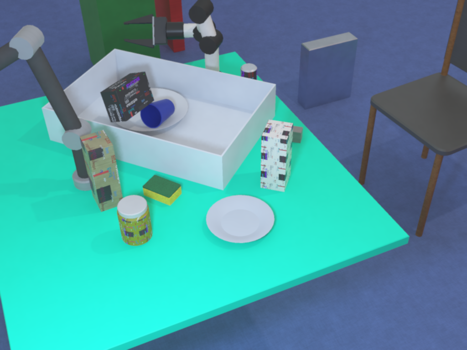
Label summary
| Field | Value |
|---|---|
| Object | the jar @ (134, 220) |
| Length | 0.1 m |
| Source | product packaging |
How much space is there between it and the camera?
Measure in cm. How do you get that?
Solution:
Physical size = 10.0 cm, as given
Edge pixels: (130, 195), (138, 245)
Size in the image = √((138 − 130)² + (245 − 195)²) = 51 px
Focal length ≈ 600 px
Distance = focal length × physical size ÷ size in the image = 600 × 10.0 ÷ 51 = 117.6 cm
